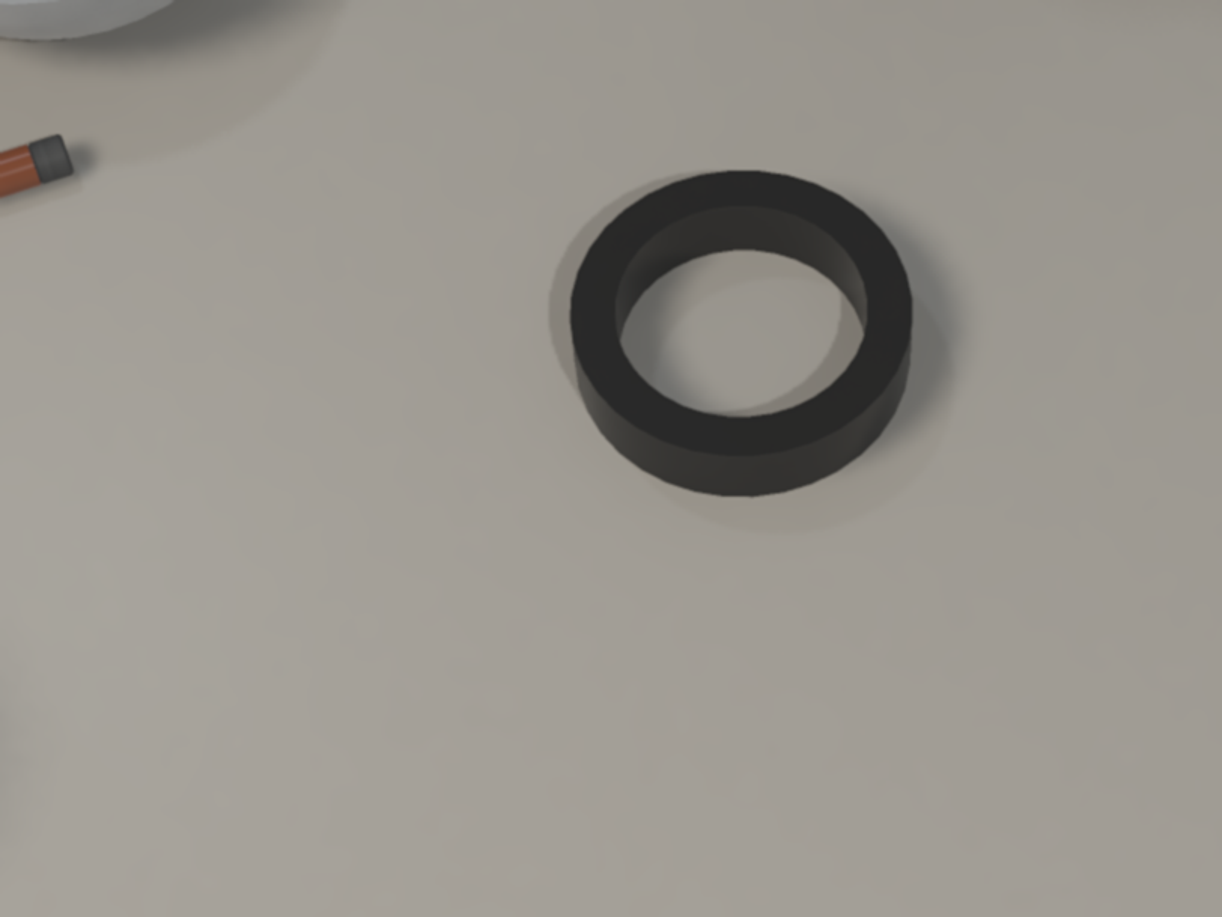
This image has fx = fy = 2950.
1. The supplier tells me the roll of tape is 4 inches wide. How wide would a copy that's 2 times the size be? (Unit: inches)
8
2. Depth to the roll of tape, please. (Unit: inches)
36
